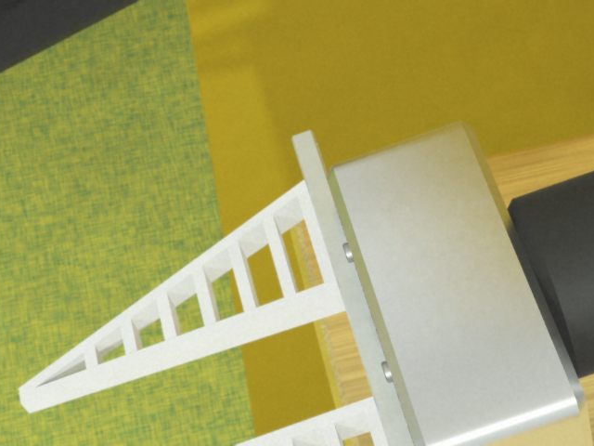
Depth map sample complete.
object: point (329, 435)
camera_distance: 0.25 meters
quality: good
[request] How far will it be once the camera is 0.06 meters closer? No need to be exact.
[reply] 0.19 meters.
